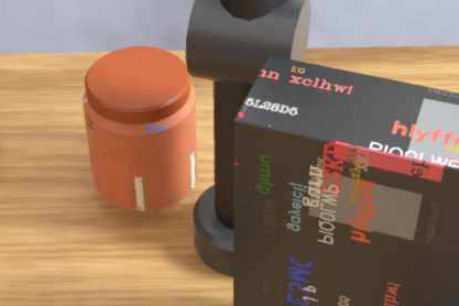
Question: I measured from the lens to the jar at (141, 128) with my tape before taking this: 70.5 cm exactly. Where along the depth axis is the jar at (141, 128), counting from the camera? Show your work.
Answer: Distance from the camera ≈ 70.5 cm, as given
No estimate is needed, so the answer is 70.5 cm.
